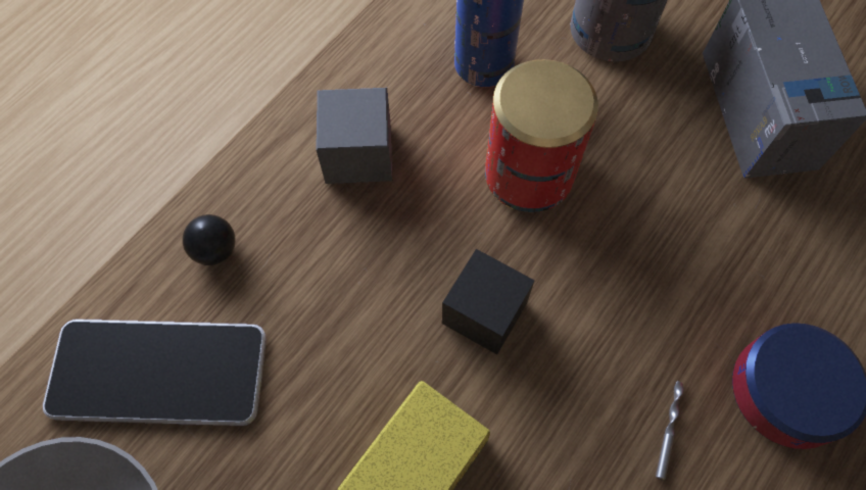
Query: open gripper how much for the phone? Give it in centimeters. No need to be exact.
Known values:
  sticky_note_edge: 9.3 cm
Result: 8 cm
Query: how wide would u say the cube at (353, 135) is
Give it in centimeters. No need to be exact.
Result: 6 cm
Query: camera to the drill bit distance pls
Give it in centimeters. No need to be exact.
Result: 54 cm
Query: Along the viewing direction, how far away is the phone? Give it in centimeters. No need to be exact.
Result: 55 cm
